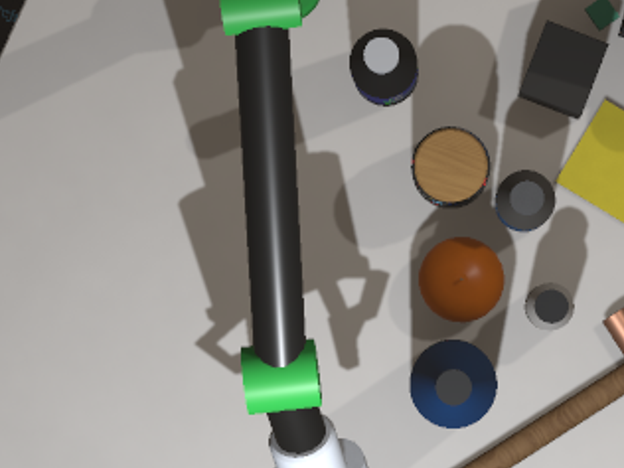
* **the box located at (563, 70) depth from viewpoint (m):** 3.12
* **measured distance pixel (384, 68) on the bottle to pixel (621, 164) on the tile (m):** 0.32
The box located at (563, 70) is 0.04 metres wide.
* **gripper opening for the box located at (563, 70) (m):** 0.04
